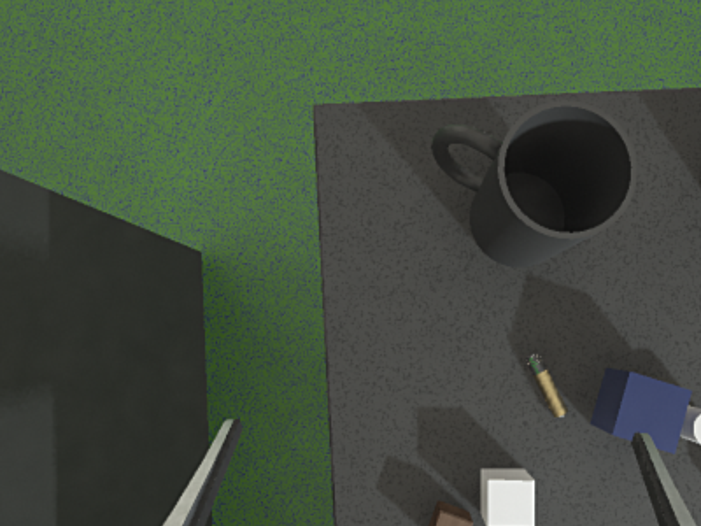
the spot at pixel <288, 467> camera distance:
39 in
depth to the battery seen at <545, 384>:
13.6 in
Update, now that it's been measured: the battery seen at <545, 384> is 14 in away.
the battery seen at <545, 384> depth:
14 in
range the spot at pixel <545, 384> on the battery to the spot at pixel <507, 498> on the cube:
3.1 in
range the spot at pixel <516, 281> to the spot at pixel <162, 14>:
40.8 in
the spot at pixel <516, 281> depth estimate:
14.9 in
